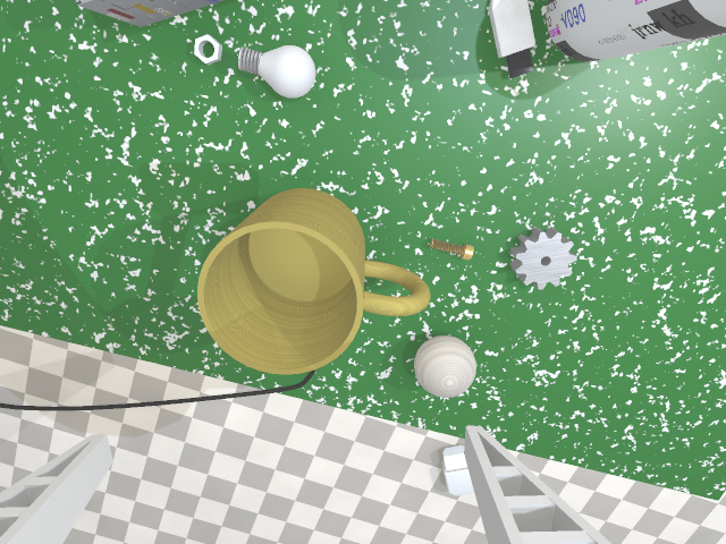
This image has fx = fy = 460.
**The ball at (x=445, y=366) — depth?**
Roughly 281mm

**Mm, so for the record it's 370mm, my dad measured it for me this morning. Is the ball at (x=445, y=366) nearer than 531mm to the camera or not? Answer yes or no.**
Yes

